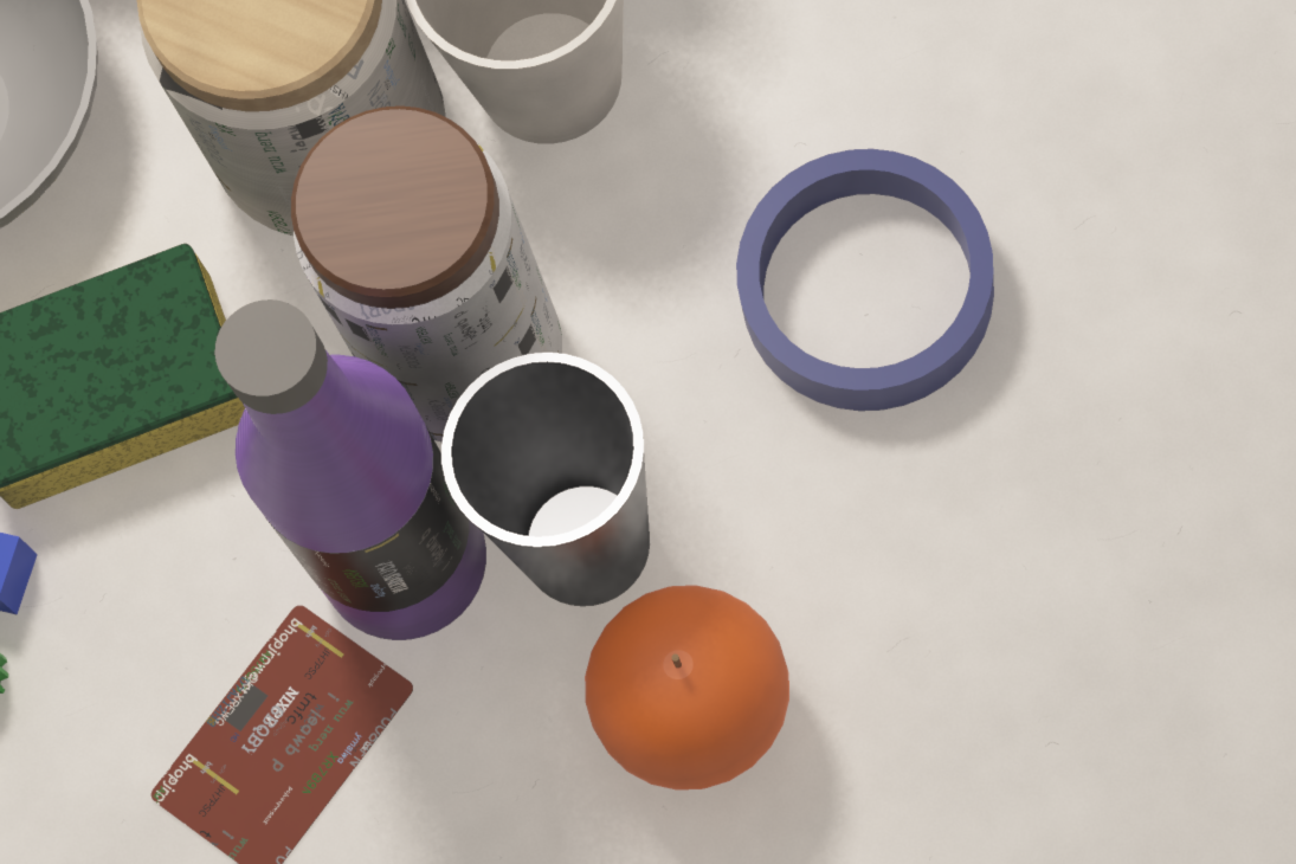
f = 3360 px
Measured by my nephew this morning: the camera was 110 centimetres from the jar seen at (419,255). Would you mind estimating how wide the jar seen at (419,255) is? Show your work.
Distance from the camera ≈ 110.0 cm, as given
Edge pixels: (330, 317), (515, 209)
Size in pixels = √((515 - 330)² + (317 - 209)²) = 214 px
Physical size = distance from the camera · size in pixels / focal length = 110.0 · 214 / 3360 = 7.0 cm
